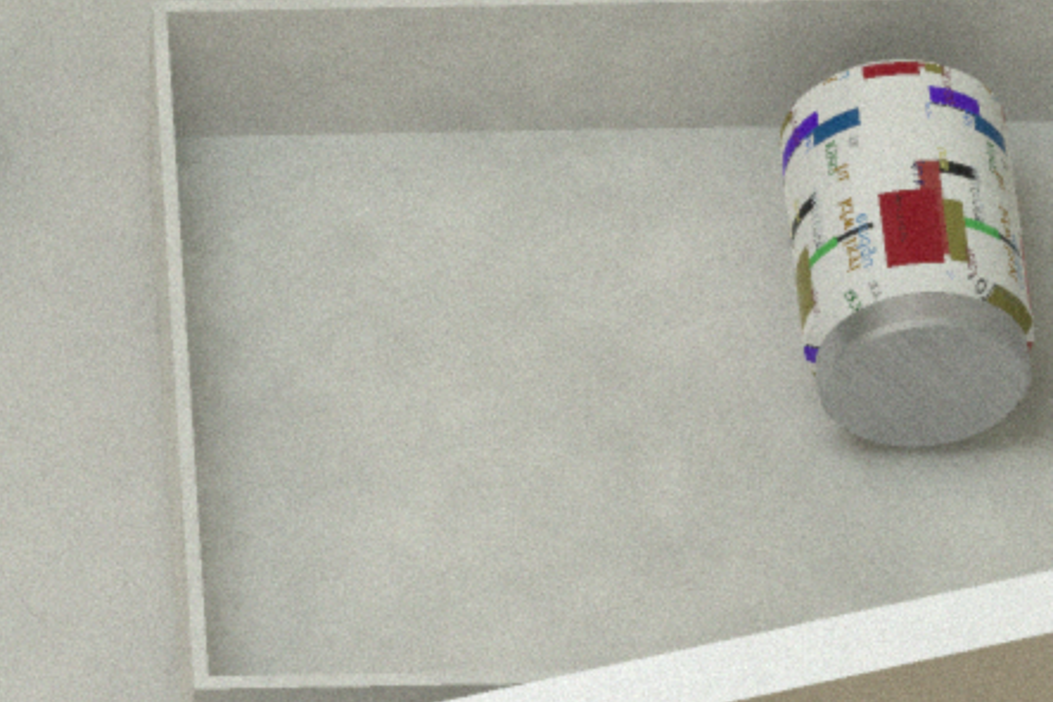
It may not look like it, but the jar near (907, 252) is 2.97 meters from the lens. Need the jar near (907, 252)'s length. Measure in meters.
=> 0.13
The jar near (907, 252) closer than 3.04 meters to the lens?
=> yes
